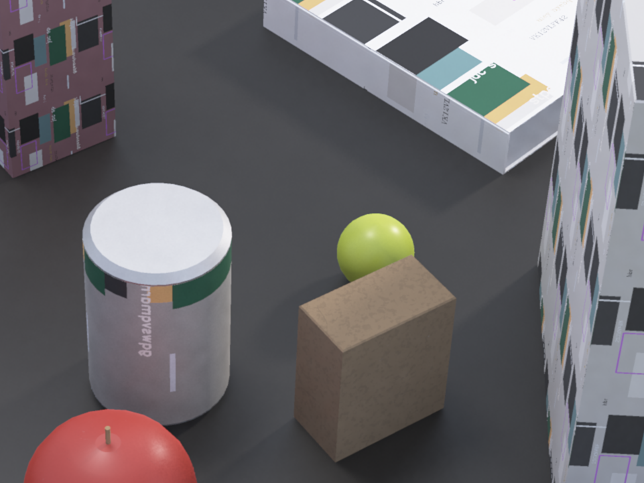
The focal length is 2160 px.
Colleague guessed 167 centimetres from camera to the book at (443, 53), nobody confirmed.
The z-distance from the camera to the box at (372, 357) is 107 centimetres.
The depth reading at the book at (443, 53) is 131 centimetres.
